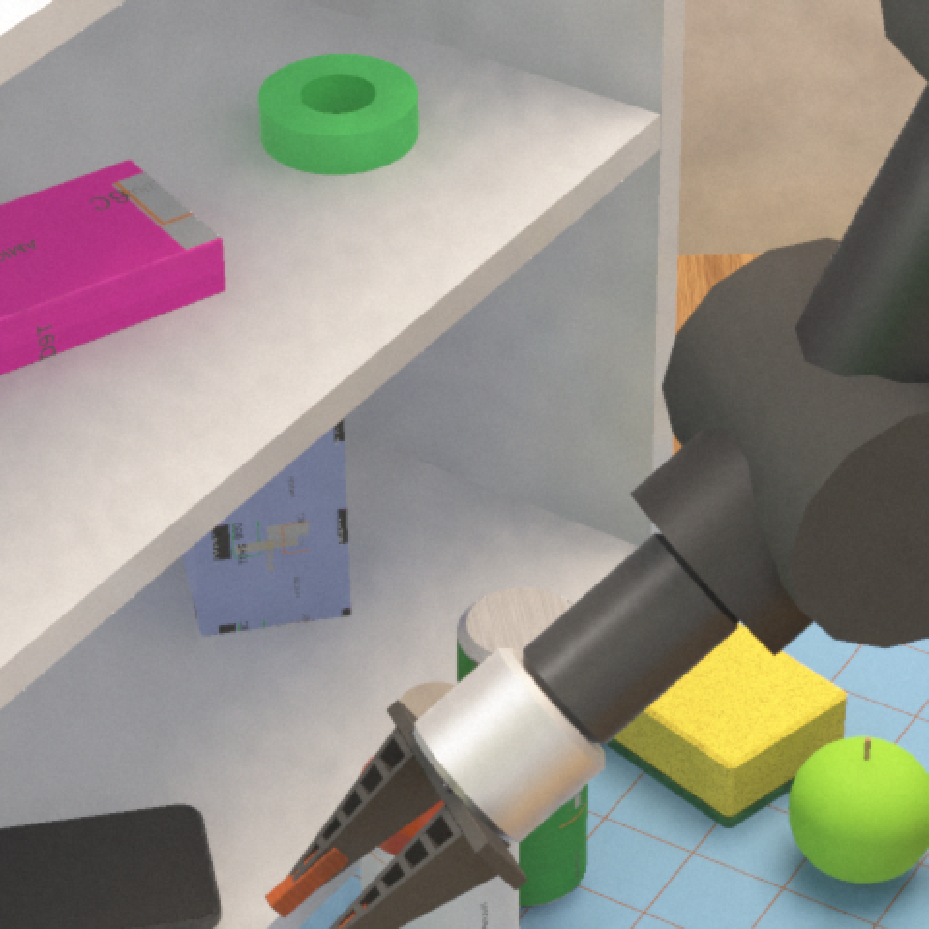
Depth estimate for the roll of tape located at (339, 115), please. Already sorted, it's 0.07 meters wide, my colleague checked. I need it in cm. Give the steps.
True span = 7.0 cm (from the question)
Opposite edges: (261, 118), (417, 111)
Span in the image = √((417 - 261)² + (118 - 111)²) = 156 px
Focal length ≈ 3570 px
Depth = focal length · true span / span in the image = 3570 · 7.0 / 156 = 160.2 cm
